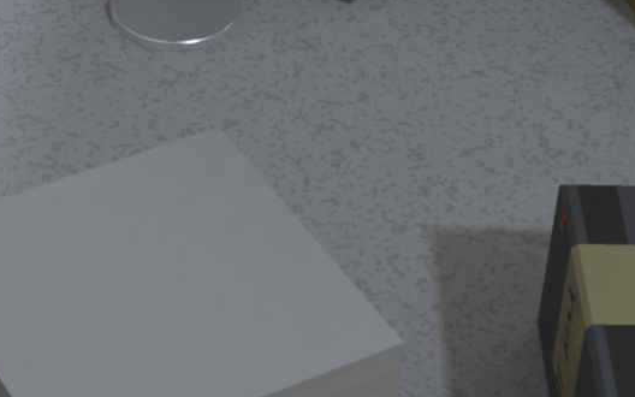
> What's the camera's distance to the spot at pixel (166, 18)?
15 inches
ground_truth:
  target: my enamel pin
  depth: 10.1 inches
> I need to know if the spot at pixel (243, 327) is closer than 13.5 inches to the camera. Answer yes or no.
yes
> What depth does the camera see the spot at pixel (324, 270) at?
11 inches
